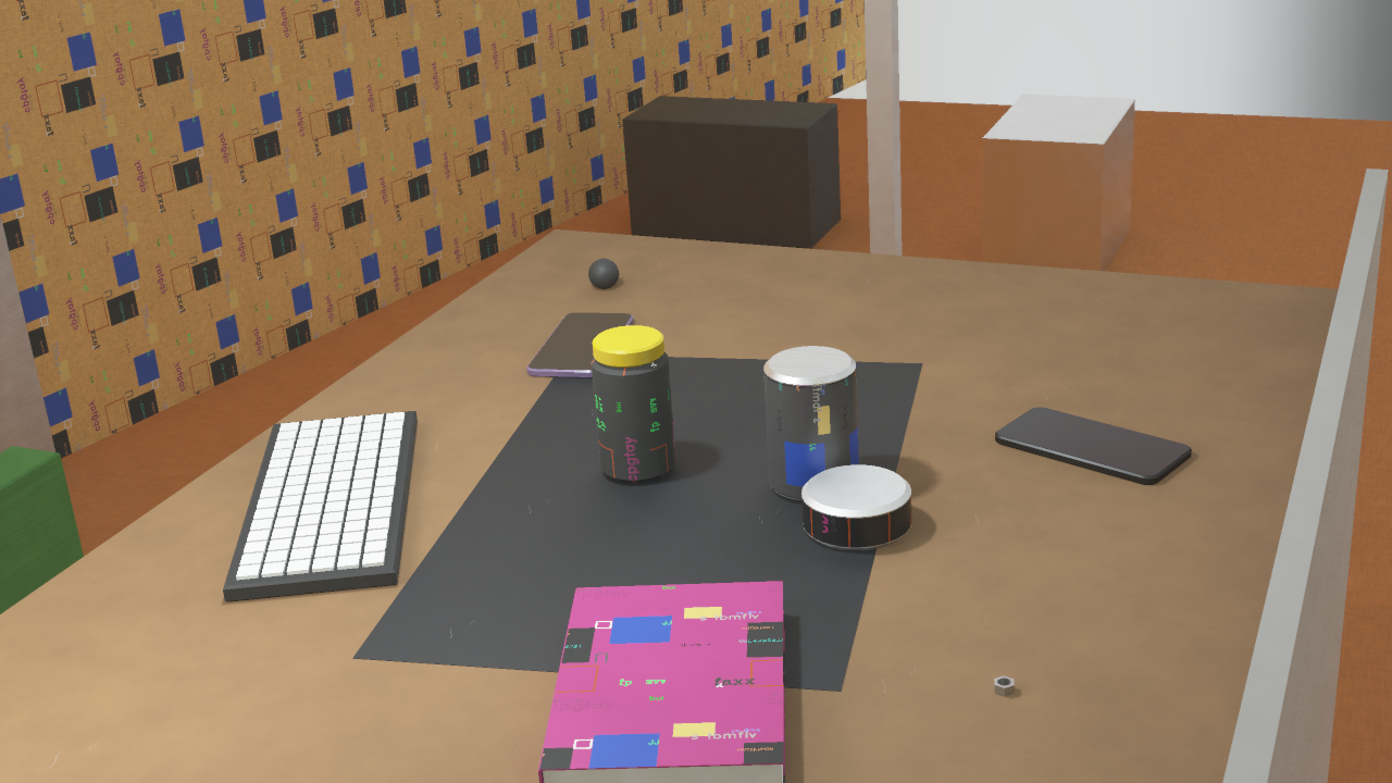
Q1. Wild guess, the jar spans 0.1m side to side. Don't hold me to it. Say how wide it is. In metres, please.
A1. 0.06 m

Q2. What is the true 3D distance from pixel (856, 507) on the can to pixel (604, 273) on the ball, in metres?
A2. 0.64 m

